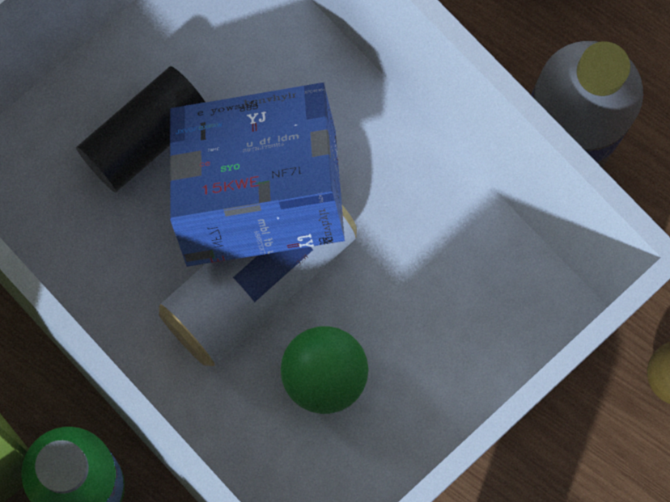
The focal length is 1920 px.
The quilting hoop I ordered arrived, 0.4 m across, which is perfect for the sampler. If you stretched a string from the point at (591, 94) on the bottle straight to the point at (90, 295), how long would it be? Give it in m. 0.36 m.
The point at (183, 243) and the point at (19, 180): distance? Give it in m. 0.15 m.
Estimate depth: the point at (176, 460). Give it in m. 1.09 m.
